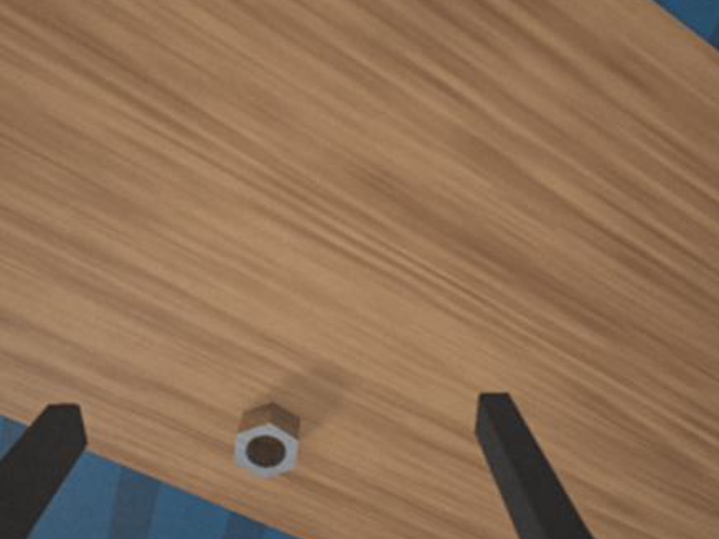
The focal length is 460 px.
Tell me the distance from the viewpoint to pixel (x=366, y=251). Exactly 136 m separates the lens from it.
I think there's been a mix-up: it looks like 136 mm, not 136 m.
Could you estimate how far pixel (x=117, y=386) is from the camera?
150 mm
